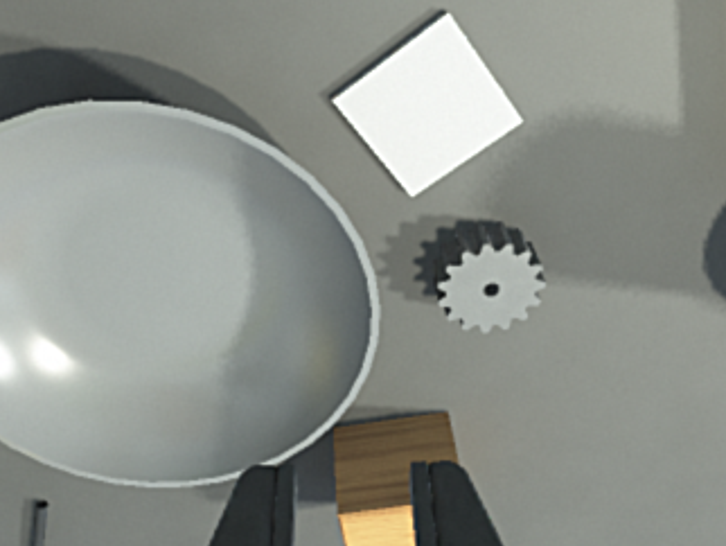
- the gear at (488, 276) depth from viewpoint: 33cm
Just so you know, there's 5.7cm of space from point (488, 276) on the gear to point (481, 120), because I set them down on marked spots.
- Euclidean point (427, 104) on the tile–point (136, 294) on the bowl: 13.1cm
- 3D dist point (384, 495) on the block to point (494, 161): 13.7cm
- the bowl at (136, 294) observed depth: 32cm
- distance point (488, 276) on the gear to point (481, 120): 5.7cm
